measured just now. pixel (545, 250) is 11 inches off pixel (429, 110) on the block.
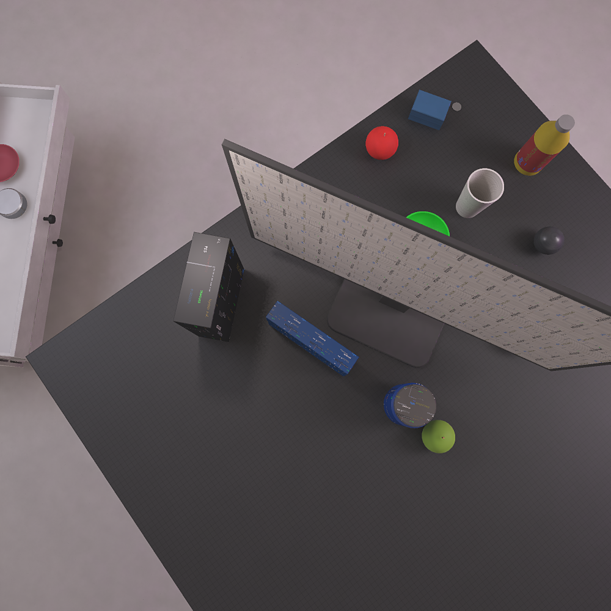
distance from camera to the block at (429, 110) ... 33 inches
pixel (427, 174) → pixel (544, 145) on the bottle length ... 7 inches
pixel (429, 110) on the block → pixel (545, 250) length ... 11 inches
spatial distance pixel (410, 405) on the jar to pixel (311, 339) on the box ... 6 inches
